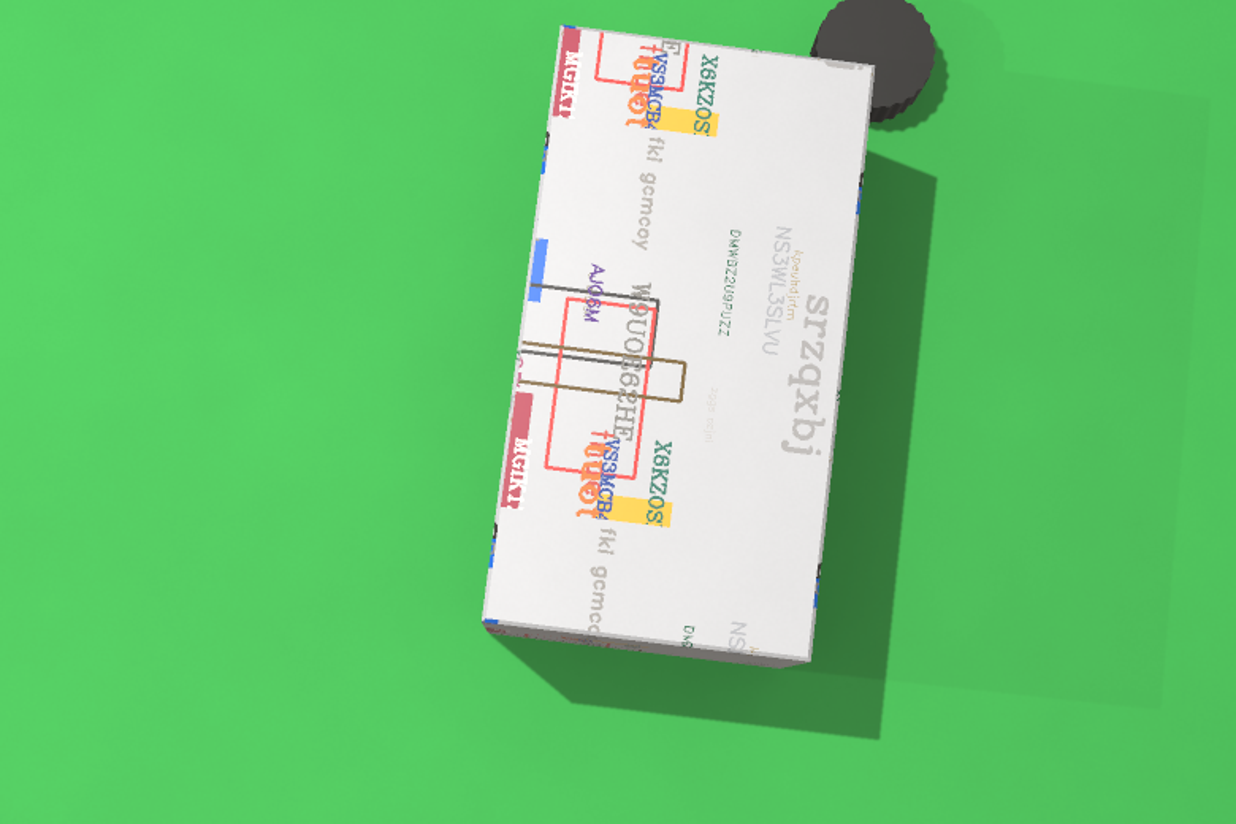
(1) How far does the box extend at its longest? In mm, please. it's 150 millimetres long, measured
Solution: It's 150 millimetres long.
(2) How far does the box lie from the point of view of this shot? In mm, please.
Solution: It's 619 millimetres away.
